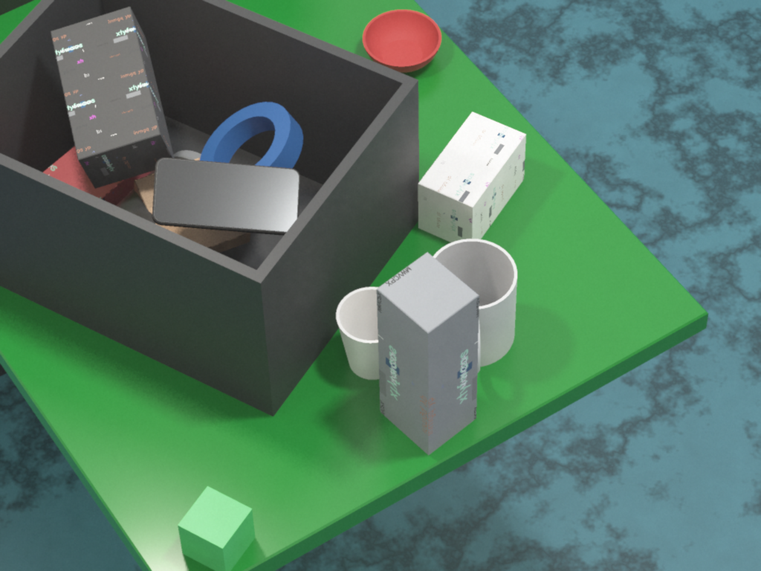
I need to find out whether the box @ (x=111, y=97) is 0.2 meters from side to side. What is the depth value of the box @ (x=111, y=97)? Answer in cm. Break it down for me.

Real span ≈ 9.5 cm
Endpoints: (67, 108), (157, 87)
Span in pixels = sqrt((157 - 67)^2 + (108 - 87)^2) = 92 px
Focal length ≈ 2320 px
Depth = focal length * real span / span in pixels = 2320 * 9.5 / 92 = 239.6 cm
